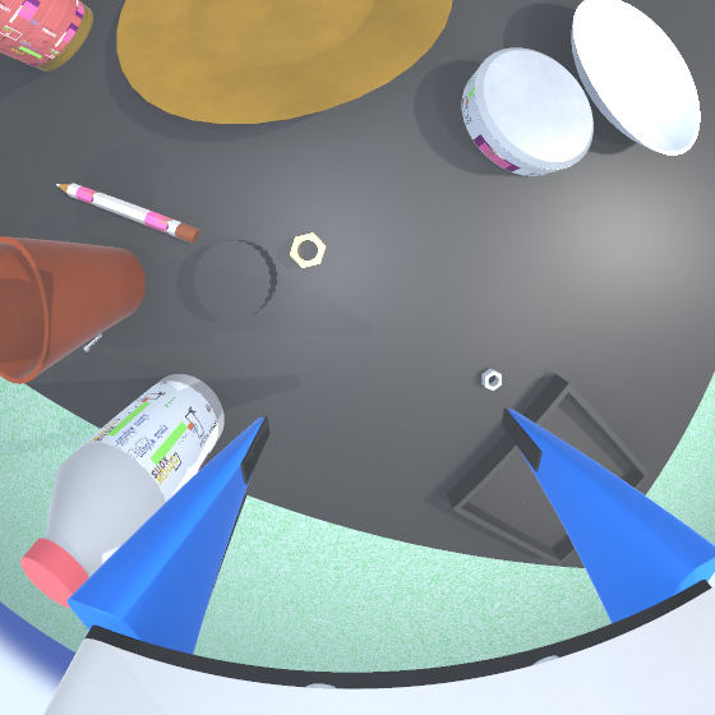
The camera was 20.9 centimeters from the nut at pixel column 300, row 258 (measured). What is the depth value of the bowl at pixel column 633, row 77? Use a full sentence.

The distance between the lens and the bowl at pixel column 633, row 77 is 16.9 centimeters.

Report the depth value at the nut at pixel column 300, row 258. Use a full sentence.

The camera depth at the nut at pixel column 300, row 258 is 20.9 centimeters.

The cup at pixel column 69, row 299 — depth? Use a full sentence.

Measured from the camera, the cup at pixel column 69, row 299 is 13.3 centimeters away.

